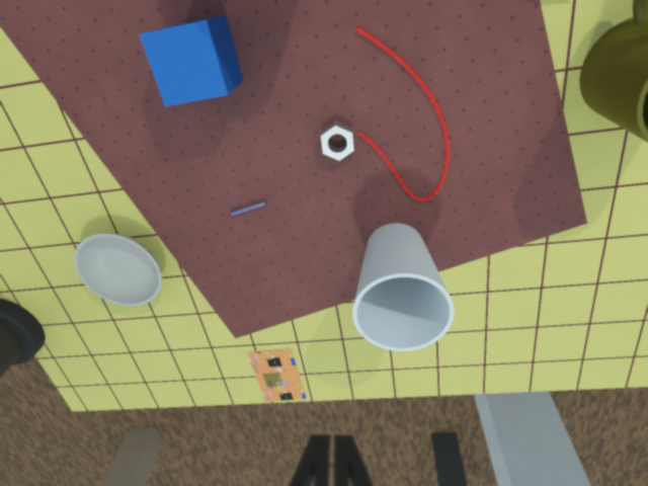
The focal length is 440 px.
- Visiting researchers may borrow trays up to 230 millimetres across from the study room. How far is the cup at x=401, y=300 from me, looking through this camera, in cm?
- 40.4 centimetres.
